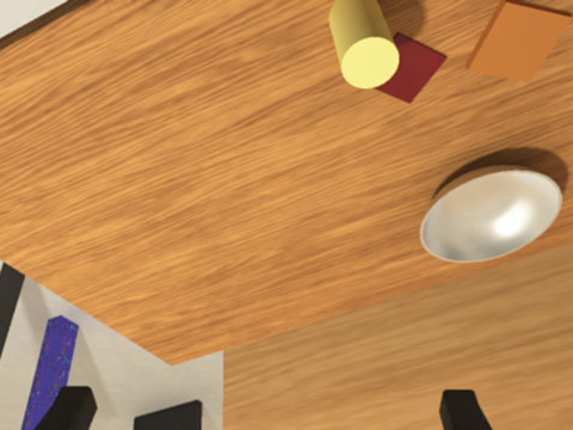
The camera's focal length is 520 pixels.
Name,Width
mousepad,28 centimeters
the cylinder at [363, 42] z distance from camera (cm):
34
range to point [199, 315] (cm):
71
